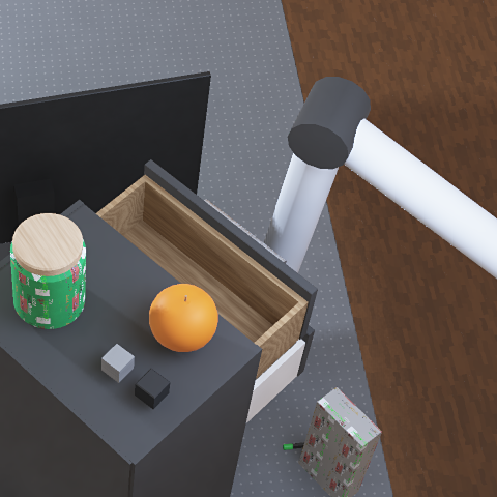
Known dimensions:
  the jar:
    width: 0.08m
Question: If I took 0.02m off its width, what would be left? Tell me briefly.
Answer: That would be 0.06m.

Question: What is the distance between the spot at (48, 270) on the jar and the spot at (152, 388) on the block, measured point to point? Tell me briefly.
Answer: I get 0.17m.

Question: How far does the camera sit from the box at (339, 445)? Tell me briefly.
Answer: The camera is 1.84m from the box at (339, 445).

